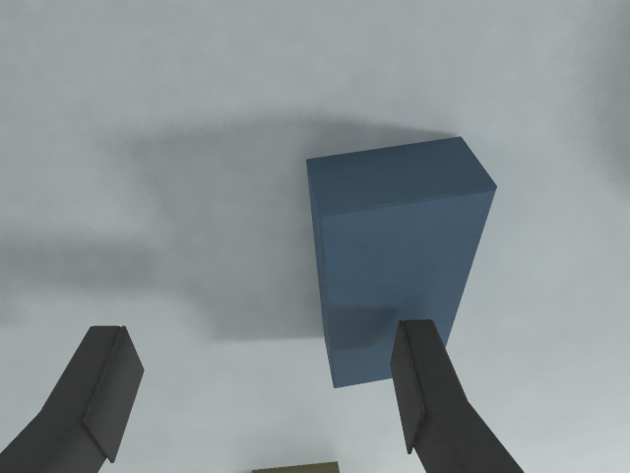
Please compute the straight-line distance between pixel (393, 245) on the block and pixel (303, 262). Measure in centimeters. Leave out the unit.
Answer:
3.6
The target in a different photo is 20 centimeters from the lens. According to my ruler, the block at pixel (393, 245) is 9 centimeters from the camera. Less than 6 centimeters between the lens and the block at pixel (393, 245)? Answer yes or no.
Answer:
no
